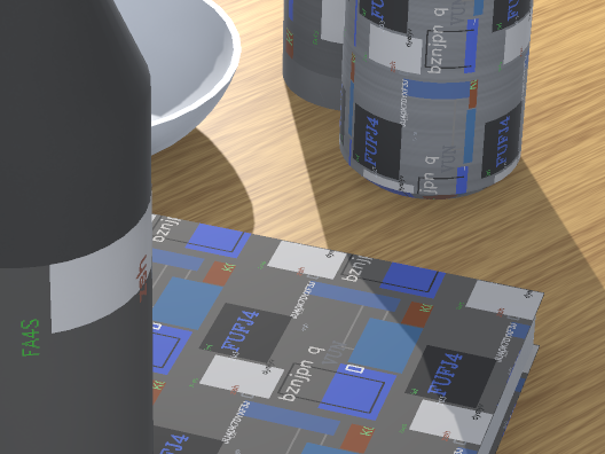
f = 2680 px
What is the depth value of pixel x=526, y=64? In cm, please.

101.8

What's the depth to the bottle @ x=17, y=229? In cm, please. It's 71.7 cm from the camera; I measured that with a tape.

71.7

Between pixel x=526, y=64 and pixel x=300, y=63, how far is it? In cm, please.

10.6

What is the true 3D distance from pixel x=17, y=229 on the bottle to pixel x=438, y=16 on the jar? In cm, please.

29.9

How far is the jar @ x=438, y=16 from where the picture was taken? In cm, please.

97.7

